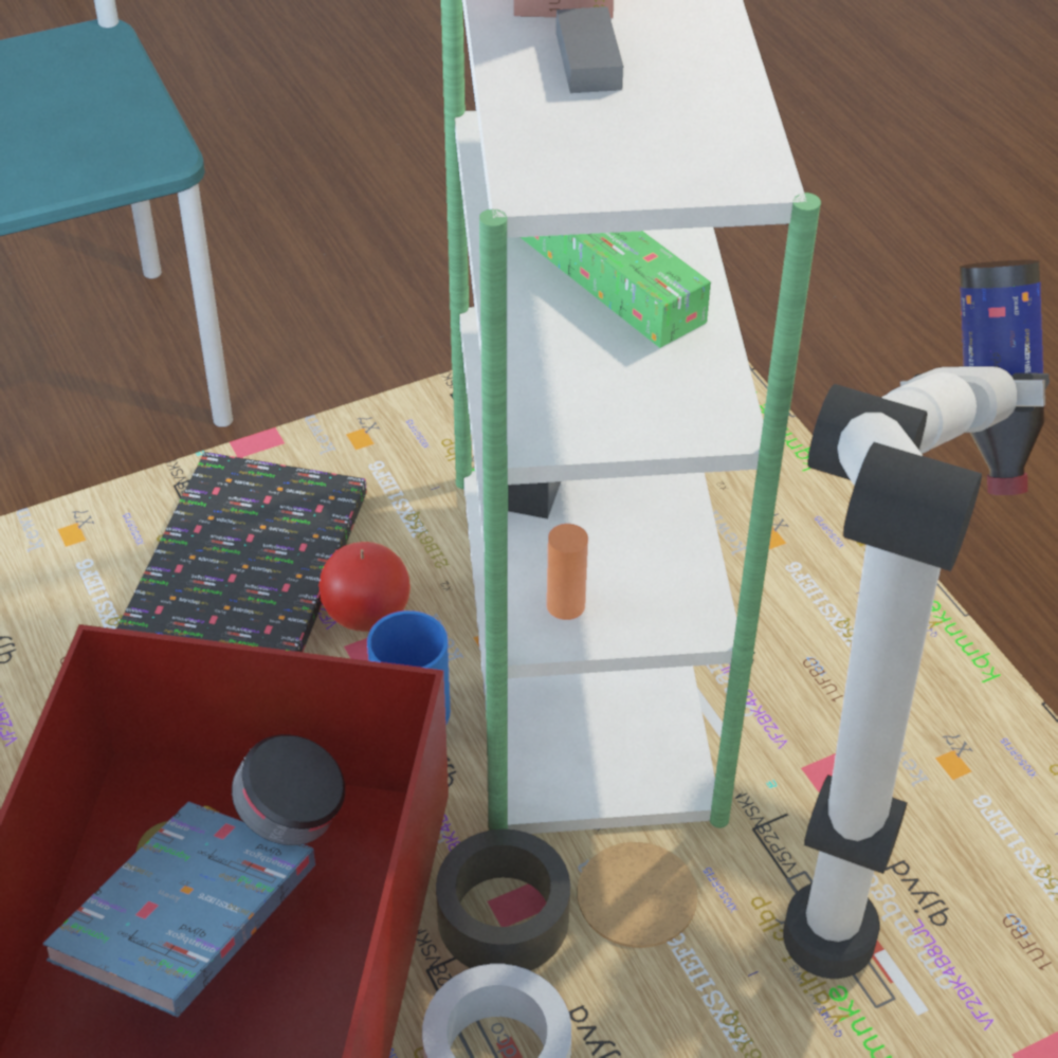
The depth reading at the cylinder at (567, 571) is 1.4 metres.
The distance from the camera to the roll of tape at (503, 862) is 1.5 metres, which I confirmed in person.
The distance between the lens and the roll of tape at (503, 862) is 1.5 metres.
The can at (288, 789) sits 1.4 metres from the camera.
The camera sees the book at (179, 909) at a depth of 1.4 metres.
